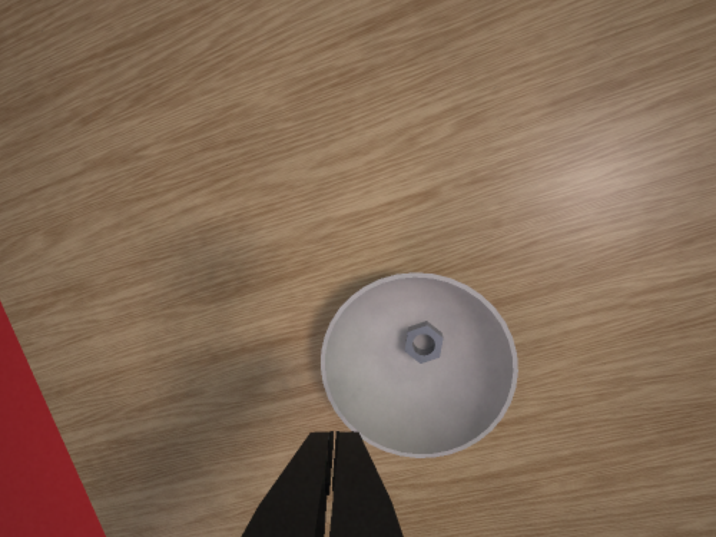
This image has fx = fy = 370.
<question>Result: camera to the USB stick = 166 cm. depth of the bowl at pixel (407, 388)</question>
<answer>Roughly 28 cm.</answer>
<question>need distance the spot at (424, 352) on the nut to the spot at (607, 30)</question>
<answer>Roughly 24 cm.</answer>
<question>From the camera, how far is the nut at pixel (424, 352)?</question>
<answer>Roughly 27 cm.</answer>
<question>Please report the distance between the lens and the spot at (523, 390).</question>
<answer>Roughly 27 cm.</answer>
